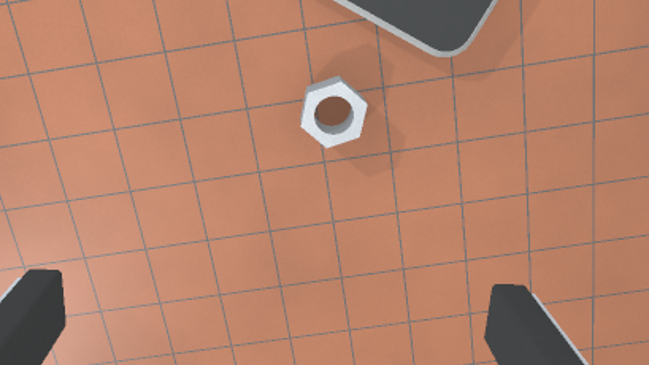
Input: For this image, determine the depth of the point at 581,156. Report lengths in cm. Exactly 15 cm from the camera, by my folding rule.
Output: 15
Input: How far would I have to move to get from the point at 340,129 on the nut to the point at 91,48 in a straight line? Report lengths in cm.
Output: 6.2
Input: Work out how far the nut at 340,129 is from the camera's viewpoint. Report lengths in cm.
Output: 13.9
